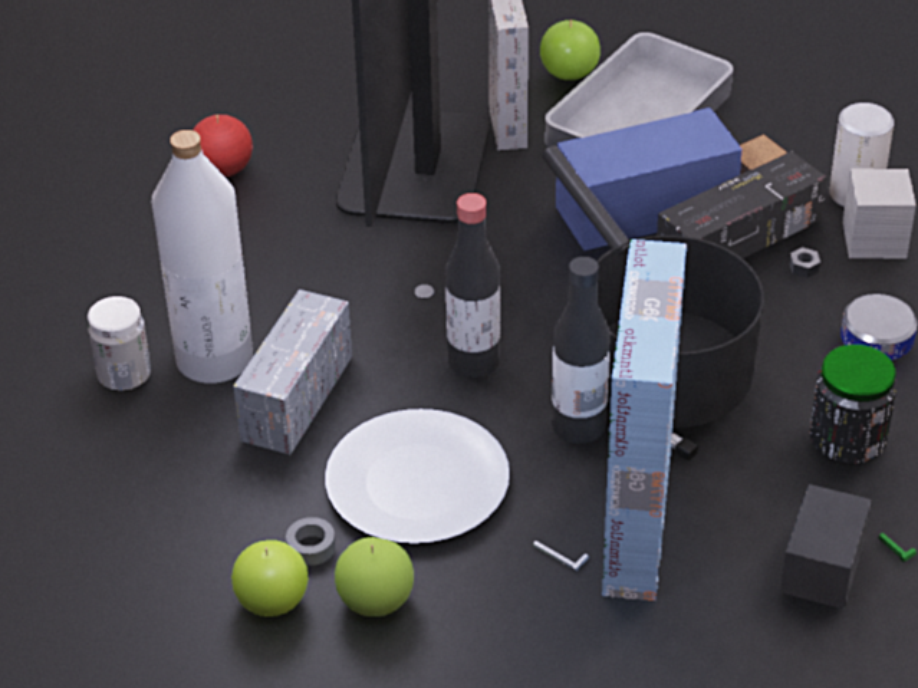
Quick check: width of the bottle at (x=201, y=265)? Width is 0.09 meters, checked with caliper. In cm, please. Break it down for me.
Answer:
Real span = 9.0 cm (given)
Answer: 9.0 cm
